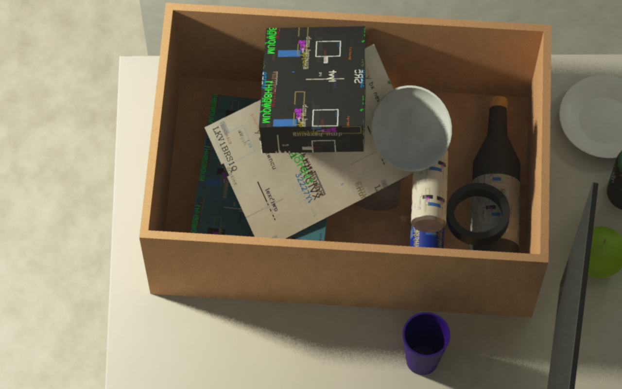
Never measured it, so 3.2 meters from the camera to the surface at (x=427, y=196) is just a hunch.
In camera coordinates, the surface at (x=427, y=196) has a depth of 2.86 meters.
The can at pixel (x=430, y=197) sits 2.86 meters from the camera.
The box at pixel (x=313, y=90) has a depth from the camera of 2.84 meters.
